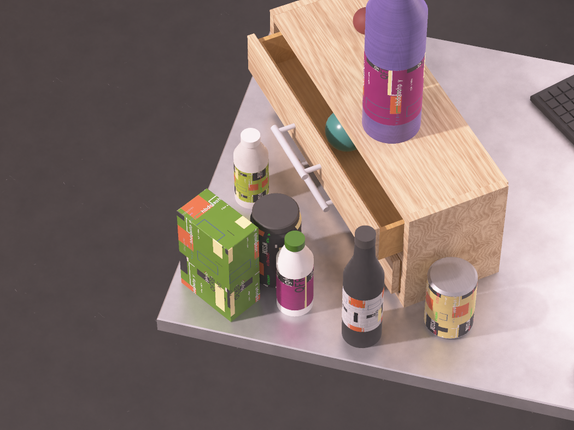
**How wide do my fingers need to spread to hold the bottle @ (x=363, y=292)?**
Around 0.06 m.

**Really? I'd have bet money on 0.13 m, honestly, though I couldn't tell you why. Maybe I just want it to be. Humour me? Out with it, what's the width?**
Around 0.06 m.

